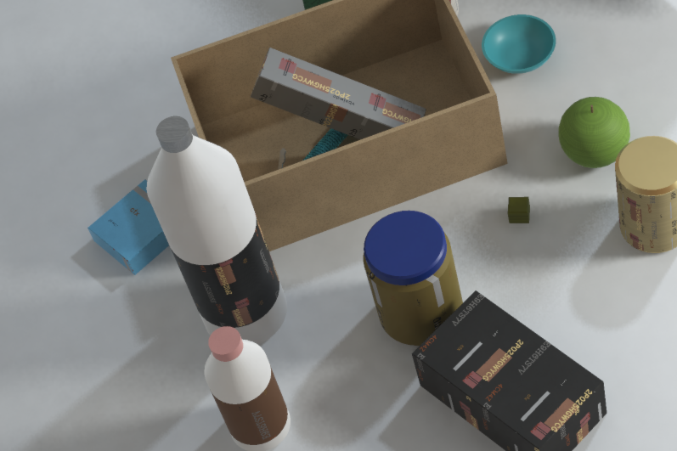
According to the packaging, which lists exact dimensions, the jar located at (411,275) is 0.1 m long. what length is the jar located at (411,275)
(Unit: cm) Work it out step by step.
Physical size = 10.0 cm (your figure)
Answer: 10.0 cm
